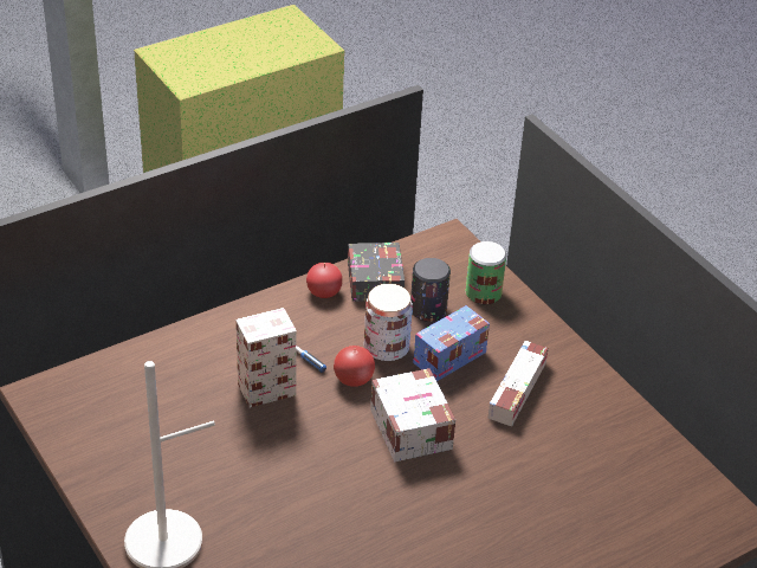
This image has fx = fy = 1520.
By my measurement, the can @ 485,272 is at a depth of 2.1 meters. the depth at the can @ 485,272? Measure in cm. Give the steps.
Distance from the camera: about 210.0 cm (as stated)
Answer: 210.0 cm
